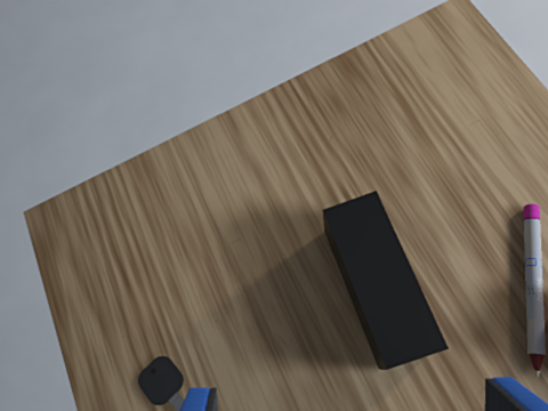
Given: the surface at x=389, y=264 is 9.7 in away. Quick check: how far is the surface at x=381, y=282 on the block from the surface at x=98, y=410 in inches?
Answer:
7.6
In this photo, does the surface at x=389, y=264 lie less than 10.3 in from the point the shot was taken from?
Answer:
Yes
